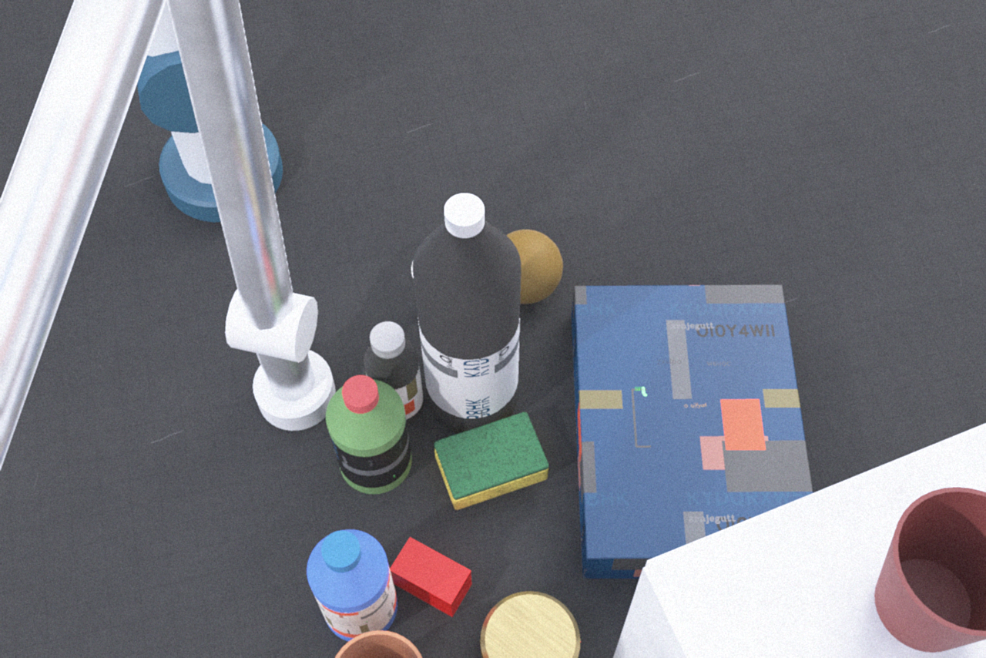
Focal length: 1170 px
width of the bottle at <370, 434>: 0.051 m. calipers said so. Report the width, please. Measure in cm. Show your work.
Physical size ≈ 5.1 cm (as stated)
There's nothing to calculate: the width is 5.1 cm.
